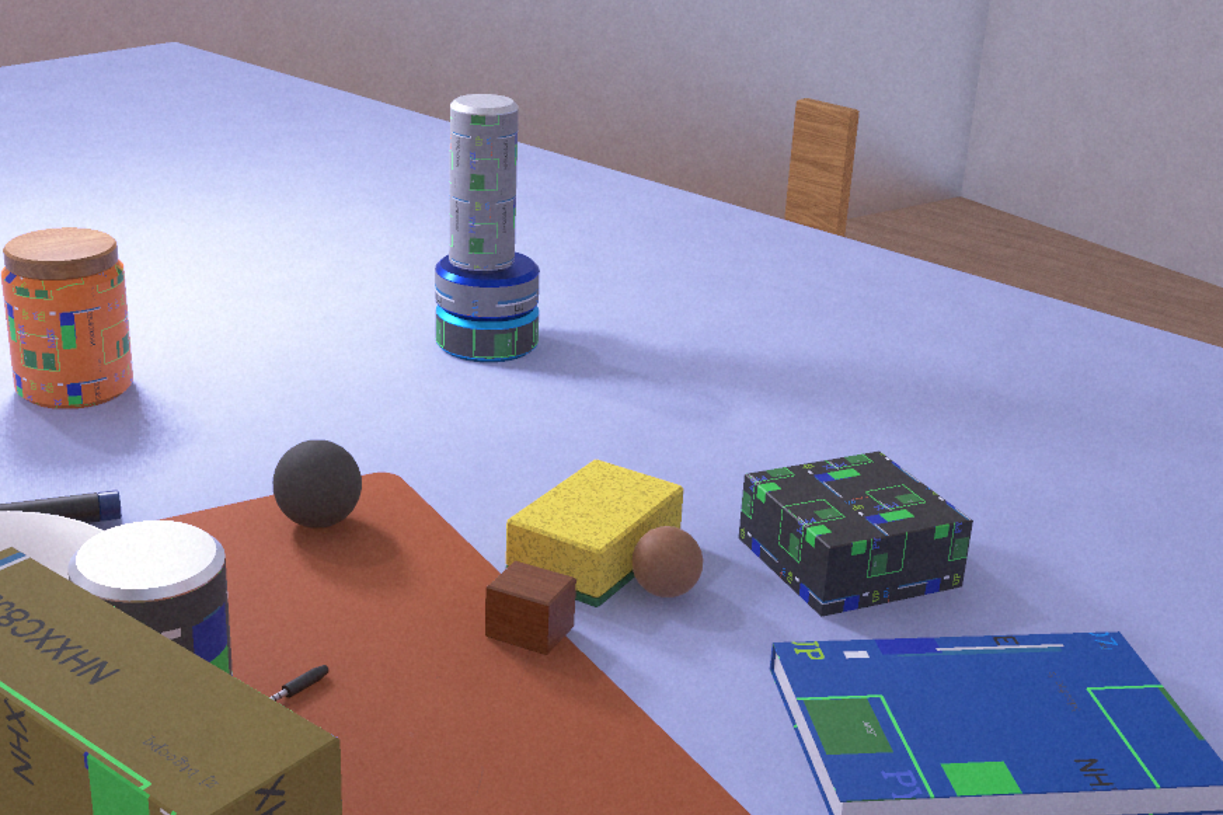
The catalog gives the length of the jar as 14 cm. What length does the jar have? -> Using the given value, 14 cm.
